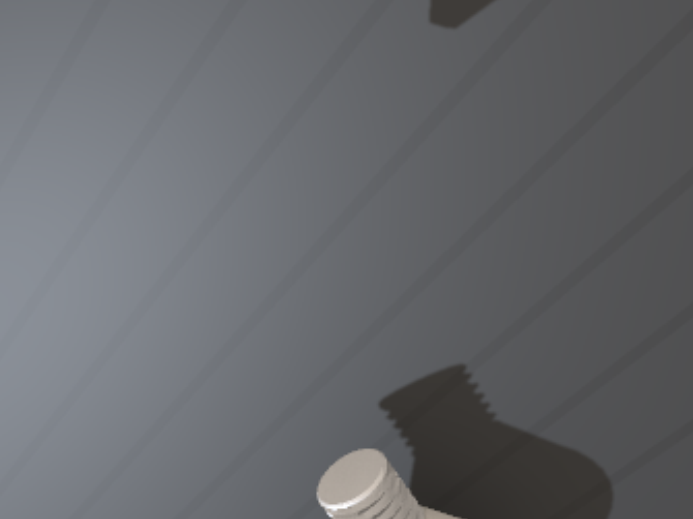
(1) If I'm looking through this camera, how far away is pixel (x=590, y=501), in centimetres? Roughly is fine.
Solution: 21
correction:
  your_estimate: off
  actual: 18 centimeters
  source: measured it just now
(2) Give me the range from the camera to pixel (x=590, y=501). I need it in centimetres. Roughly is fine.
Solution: 18
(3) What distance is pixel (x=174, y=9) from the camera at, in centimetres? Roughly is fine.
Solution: 14
